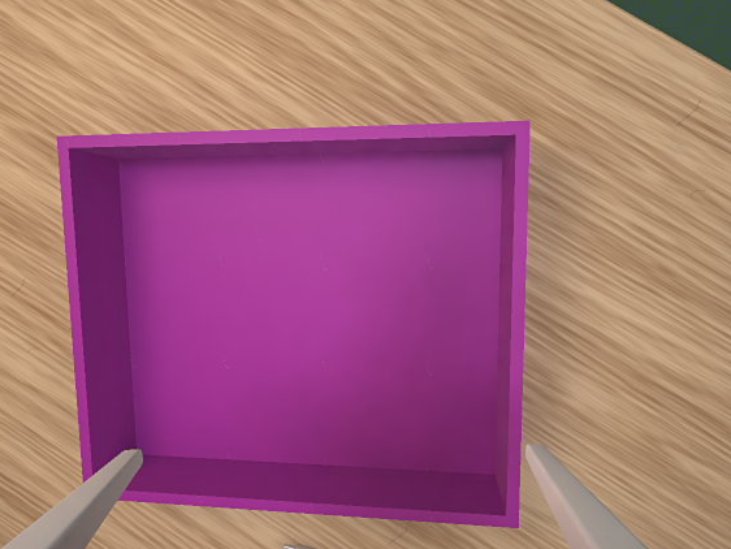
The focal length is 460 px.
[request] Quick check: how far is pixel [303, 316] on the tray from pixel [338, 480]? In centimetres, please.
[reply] 9.6 cm
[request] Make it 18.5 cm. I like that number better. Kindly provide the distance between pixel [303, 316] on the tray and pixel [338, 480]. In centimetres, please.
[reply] 9.6 cm
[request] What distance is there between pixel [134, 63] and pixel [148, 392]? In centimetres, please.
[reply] 20.1 cm
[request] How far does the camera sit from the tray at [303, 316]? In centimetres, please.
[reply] 27.4 cm
